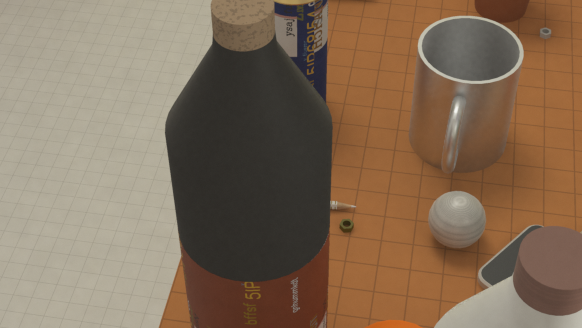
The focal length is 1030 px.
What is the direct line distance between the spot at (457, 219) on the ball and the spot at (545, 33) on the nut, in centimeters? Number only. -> 28.4
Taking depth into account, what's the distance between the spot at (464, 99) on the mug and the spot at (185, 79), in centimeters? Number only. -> 123.6
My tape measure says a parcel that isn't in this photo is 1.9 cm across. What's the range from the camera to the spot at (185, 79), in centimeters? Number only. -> 196.1
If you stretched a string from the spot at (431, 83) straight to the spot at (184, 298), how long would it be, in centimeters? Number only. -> 24.5
